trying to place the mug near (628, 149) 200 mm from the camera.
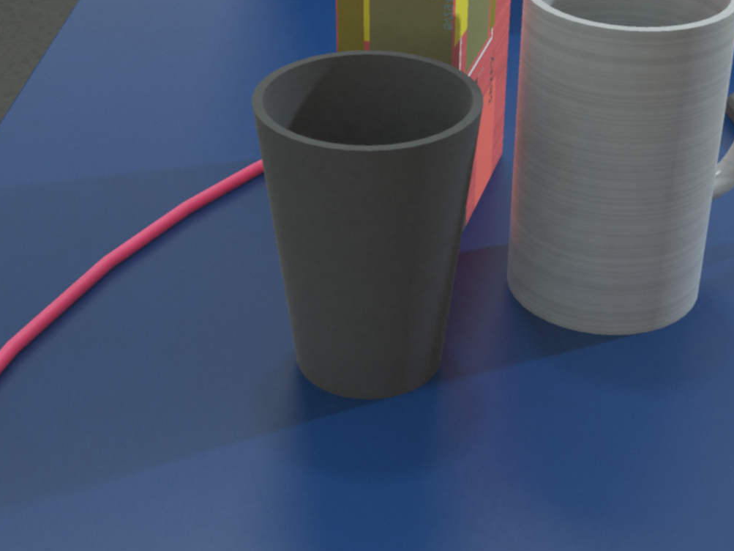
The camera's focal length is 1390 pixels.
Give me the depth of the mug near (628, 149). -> approximately 427 mm
